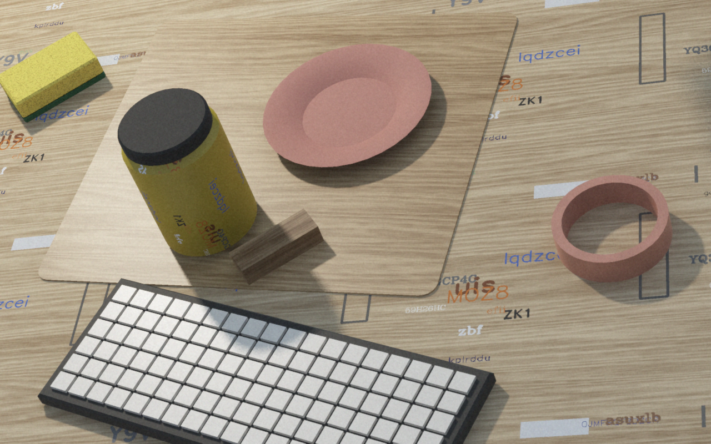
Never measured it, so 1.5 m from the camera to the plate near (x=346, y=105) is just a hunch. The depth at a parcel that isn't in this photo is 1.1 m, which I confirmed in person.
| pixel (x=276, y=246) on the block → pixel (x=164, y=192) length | 0.1 m |
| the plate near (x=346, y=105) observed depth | 1.51 m |
